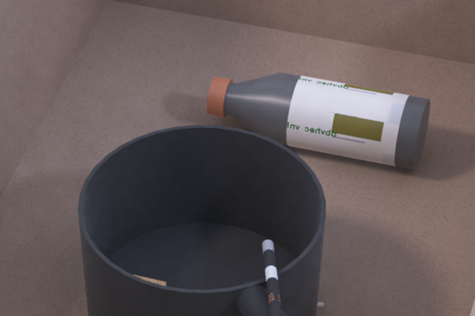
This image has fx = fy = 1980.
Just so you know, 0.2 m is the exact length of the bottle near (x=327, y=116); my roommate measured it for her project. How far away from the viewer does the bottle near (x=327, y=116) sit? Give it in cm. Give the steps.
Physical size ≈ 20.0 cm (your figure)
Opposite edges: (208, 94), (425, 135)
Size in the image = √((425 - 208)² + (135 - 94)²) = 221 px
Depth = focal length × physical size / size in the image = 1980 × 20.0 / 221 = 179.2 cm
